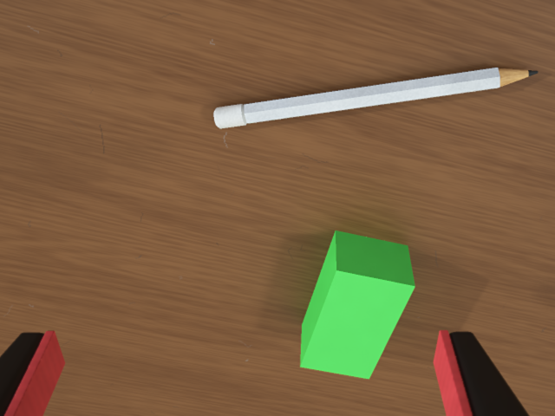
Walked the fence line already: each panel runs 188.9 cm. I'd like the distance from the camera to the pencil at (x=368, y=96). The distance between the lens and the pencil at (x=368, y=96) is 19.9 cm.
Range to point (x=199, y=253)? Relative to the camera, point (x=199, y=253) sits at a depth of 25.6 cm.
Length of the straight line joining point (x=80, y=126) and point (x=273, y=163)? From point (x=80, y=126) to point (x=273, y=163) it is 7.4 cm.
